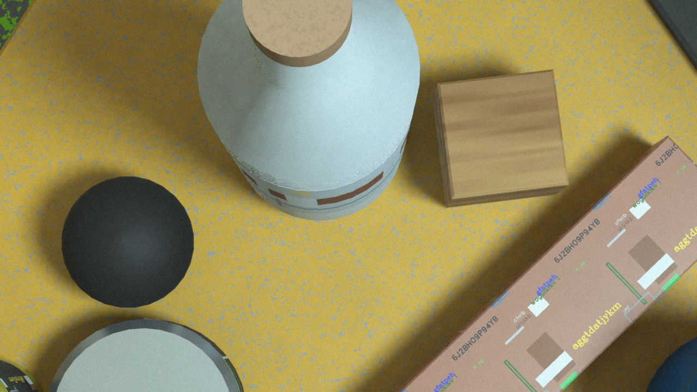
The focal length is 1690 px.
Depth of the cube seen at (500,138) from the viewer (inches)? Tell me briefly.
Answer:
It's about 27.9 inches away.
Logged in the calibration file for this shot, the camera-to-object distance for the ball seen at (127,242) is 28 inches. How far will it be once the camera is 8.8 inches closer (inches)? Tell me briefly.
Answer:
It works out to 19.2 inches.
